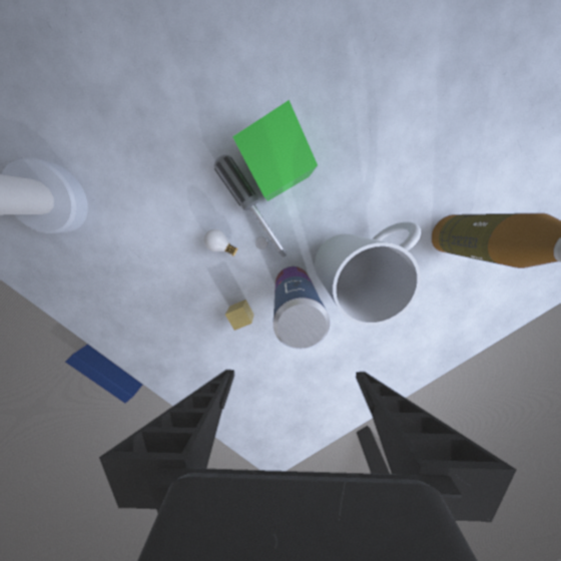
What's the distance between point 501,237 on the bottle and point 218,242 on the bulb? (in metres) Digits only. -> 0.306
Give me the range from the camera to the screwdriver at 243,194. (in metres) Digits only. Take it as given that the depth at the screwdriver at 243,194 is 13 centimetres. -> 0.13
